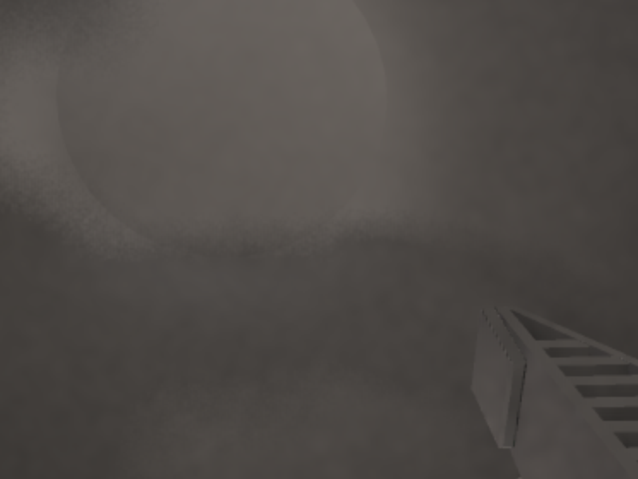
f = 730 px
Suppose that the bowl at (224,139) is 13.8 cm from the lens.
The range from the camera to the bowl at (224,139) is 13.8 cm.
